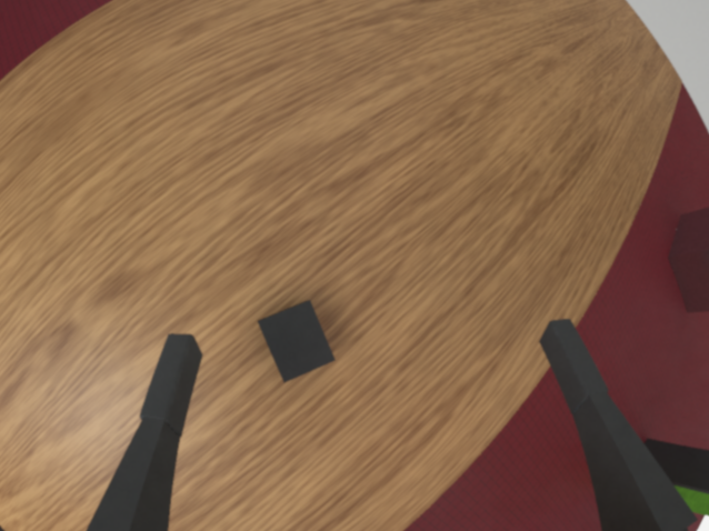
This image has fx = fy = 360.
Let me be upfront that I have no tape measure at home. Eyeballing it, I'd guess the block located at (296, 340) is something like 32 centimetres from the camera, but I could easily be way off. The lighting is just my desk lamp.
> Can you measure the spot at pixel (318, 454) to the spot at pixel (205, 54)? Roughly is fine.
Around 39 centimetres.
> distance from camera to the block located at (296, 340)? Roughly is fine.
Around 26 centimetres.
